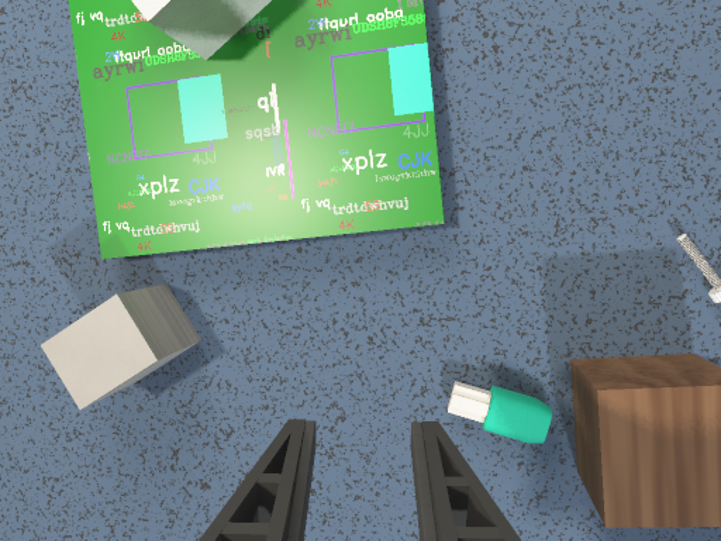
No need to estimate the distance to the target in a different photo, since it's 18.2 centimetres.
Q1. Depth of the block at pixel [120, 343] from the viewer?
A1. around 23.2 centimetres

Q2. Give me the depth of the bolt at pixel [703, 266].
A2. around 23.1 centimetres

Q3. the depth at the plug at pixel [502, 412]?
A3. around 23.8 centimetres

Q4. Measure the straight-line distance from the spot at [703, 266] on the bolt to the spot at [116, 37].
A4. around 24.9 centimetres

